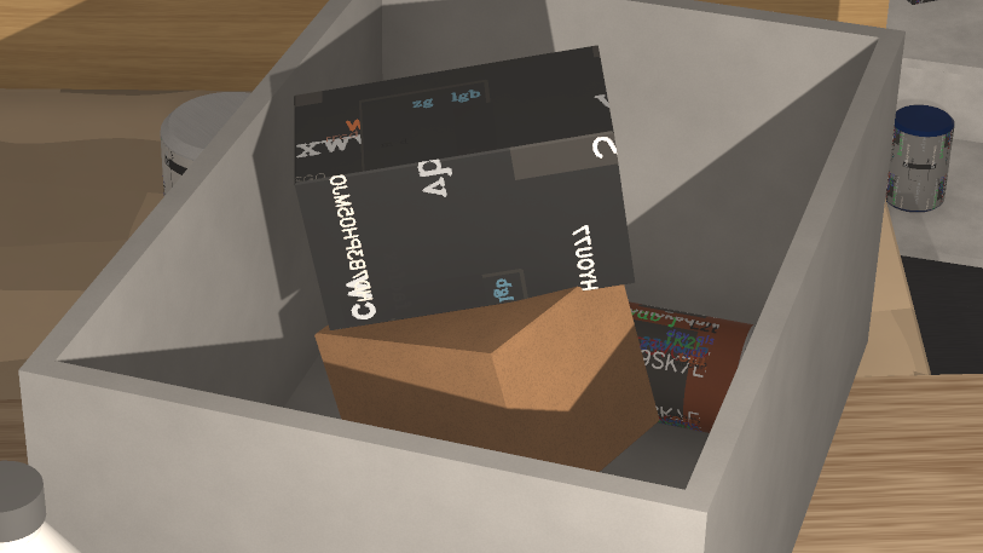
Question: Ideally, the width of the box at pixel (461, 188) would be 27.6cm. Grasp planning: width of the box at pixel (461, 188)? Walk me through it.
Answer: Depth ~ 103.4 cm
Edge pixels: (302, 215), (618, 163)
Apparent size = sqrt((618 - 302)**2 + (215 - 163)**2) = 320 px
Focal length ~ 2530 px
Physical size = depth * apparent size / focal length = 103.4 * 320 / 2530 = 13.1 cm
